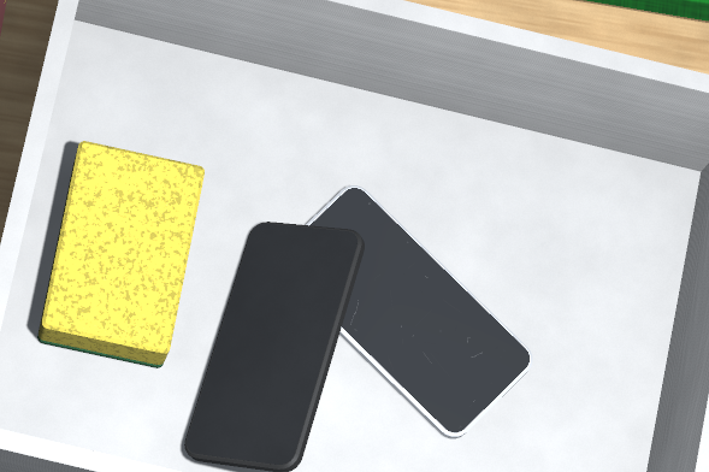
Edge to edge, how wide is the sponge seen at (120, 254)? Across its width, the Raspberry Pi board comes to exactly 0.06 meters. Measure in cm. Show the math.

Distance ~ 178.7 cm
Edges: (58, 241), (185, 268)
Span in pixels = sqrt((185 - 58)**2 + (268 - 241)**2) = 130 px
Focal length ~ 3180 px
Actual span = distance * span in pixels / focal length = 178.7 * 130 / 3180 = 7.3 cm
